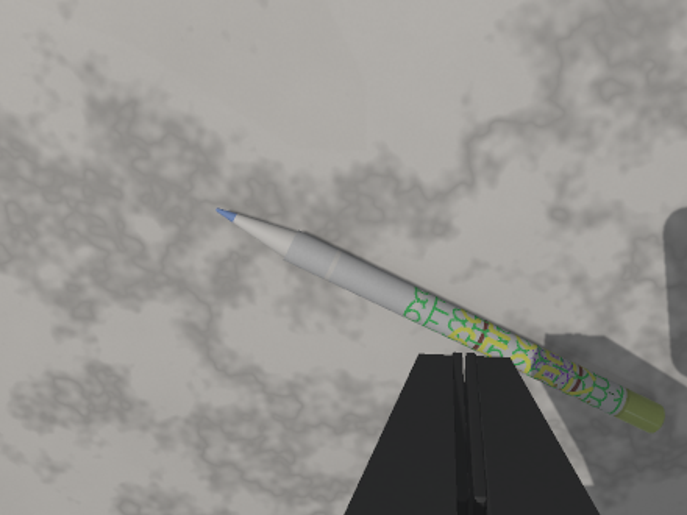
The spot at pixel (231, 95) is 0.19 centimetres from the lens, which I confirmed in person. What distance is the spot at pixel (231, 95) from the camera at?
0.19 centimetres can't be right. It looks like about 17.6 centimetres.
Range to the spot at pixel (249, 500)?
23.6 centimetres.
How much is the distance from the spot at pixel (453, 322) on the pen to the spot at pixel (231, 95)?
My estimate is 8.5 centimetres.
